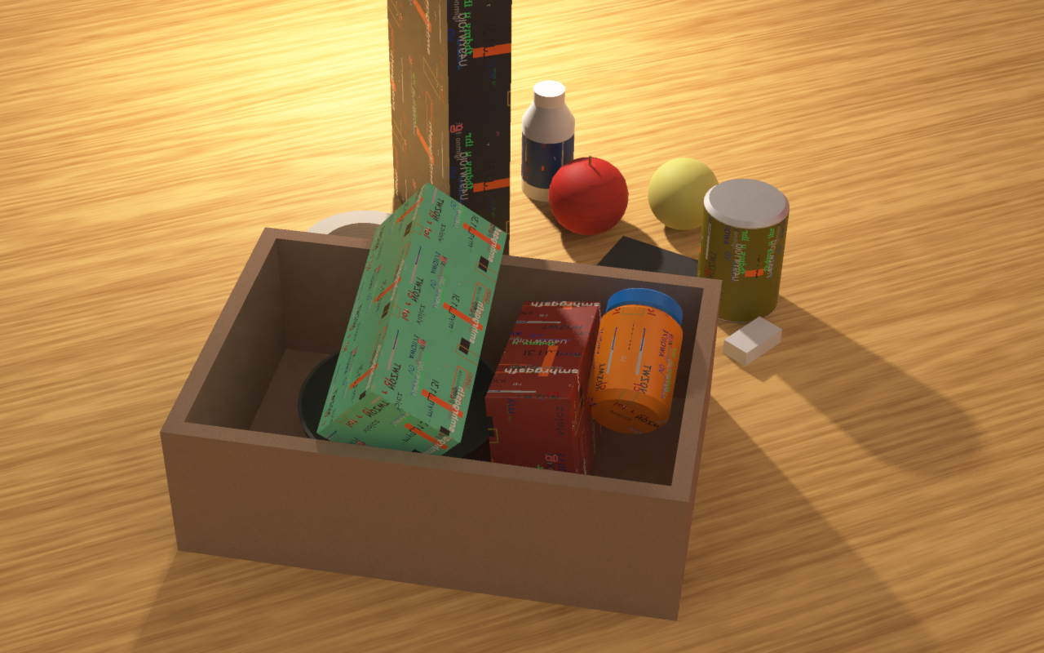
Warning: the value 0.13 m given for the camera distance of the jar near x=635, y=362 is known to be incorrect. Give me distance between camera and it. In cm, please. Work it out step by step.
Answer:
Real size ~ 11.0 cm
Edges: (623, 432), (647, 289)
Size in the image = sqrt((647 - 623)**2 + (432 - 289)**2) = 145 px
Focal length ~ 1760 px
Distance from the camera = focal length * real size / size in the image = 1760 * 11.0 / 145 = 133.5 cm
